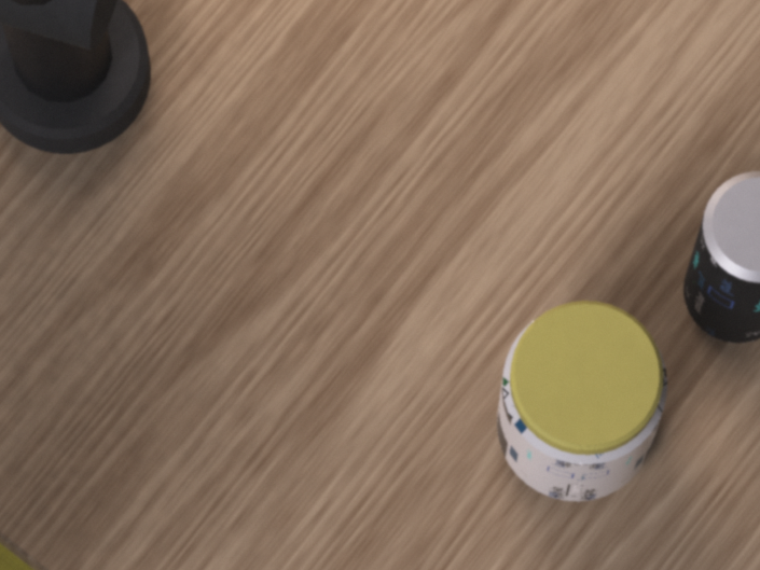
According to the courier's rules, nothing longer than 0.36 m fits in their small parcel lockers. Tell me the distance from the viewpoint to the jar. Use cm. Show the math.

Physical span ≈ 7.4 cm
Edges: (503, 381), (658, 420)
Span in the image = √((658 - 503)² + (420 - 381)²) = 160 px
Focal length ≈ 4170 px
Depth = focal length × physical span / span in the image = 4170 × 7.4 / 160 = 192.9 cm
